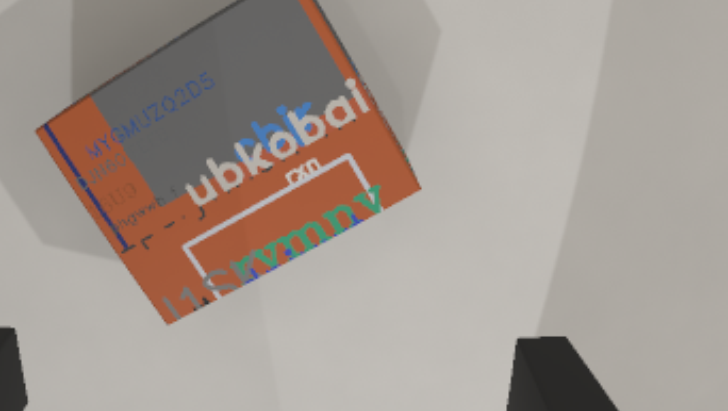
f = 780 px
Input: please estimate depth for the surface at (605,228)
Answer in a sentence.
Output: The camera is 12.2 inches from the surface at (605,228).
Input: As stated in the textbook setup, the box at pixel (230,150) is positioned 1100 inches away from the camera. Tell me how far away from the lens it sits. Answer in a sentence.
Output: It looks closer to 9.6 inches, so I'd double-check that 1100 inches.
